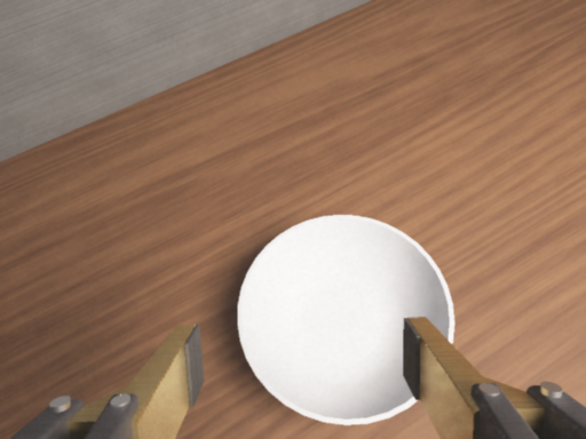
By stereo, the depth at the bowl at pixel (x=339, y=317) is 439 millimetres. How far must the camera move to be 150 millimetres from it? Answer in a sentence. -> It works out to 289 millimetres.
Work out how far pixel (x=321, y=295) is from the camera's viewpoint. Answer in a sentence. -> The camera is 455 millimetres from pixel (x=321, y=295).
